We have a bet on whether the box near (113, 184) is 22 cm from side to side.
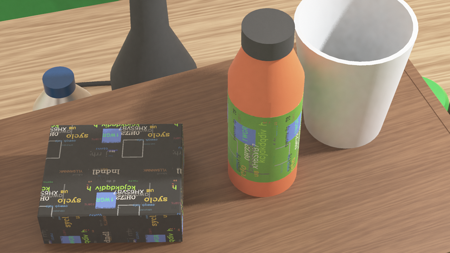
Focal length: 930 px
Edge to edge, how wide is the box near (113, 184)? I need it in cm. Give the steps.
Depth ≈ 56.8 cm
Opposite edges: (42, 184), (183, 182)
Apparent size = √((183 - 42)² + (184 - 182)²) = 141 px
Real size = depth × apparent size / focal length = 56.8 × 141 / 930 = 8.6 cm
